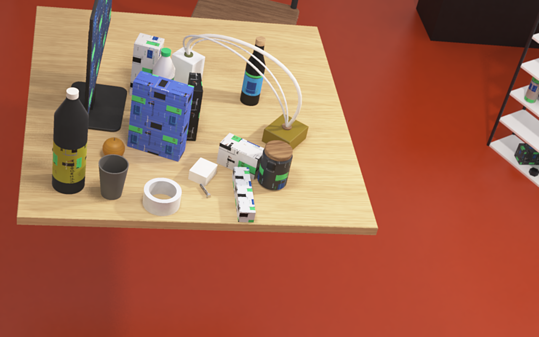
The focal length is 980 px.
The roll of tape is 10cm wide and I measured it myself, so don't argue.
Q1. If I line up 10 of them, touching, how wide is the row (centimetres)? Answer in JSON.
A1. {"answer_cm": 100}

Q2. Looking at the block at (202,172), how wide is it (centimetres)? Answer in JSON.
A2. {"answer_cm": 6}

